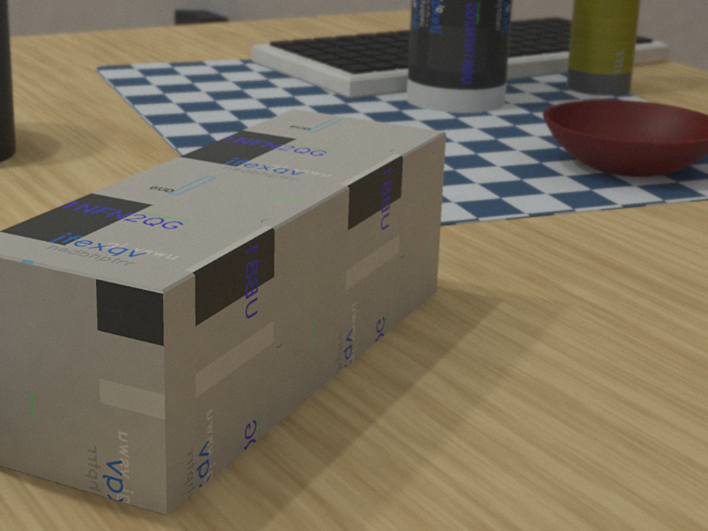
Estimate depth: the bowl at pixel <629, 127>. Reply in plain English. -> That's 78.1 centimeters.
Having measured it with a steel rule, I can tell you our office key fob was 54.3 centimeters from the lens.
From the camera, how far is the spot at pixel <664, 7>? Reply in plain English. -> Somewhere near 322.5 centimeters.
